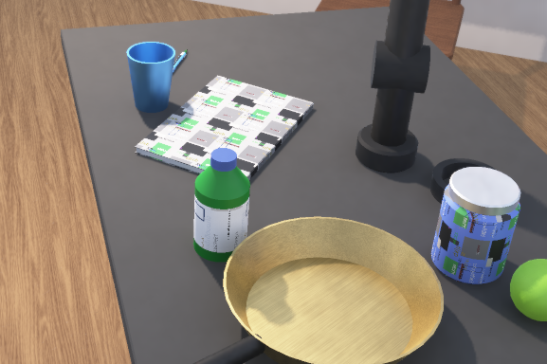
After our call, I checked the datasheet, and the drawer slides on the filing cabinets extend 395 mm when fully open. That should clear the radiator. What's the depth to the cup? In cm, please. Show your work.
Real span ≈ 5.9 cm
Edges: (131, 77), (171, 77)
Apparent span = 171 − 131 = 40 px
Focal length ≈ 860 px
Depth = focal length × real span / apparent span = 860 × 5.9 / 40 = 126.8 cm
